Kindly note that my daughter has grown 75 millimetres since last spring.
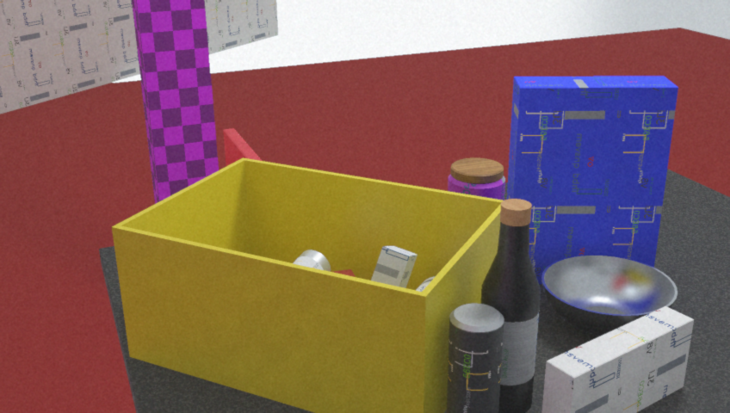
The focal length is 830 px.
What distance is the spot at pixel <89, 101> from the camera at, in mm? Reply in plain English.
4839 millimetres from the camera.

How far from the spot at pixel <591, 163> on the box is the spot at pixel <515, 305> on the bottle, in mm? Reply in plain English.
Roughly 333 millimetres in a straight line.

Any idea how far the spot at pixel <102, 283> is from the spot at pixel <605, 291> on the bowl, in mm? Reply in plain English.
About 2003 millimetres.

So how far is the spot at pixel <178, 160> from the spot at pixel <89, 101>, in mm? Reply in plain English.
I'd say 2803 millimetres.

